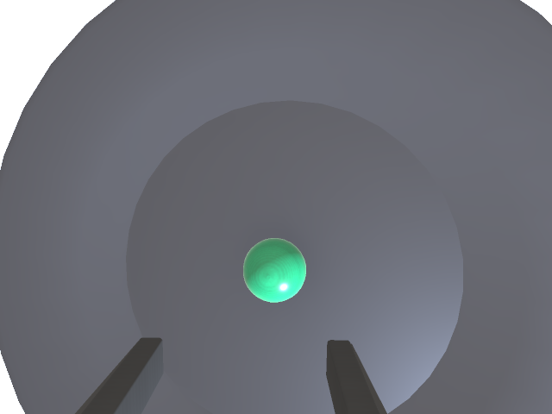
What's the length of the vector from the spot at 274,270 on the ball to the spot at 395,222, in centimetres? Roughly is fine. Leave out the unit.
5
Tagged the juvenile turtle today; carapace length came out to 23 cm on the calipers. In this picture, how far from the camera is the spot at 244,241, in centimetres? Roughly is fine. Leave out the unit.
15
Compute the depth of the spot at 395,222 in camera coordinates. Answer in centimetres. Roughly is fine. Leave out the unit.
14
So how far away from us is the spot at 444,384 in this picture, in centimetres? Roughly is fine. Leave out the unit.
14
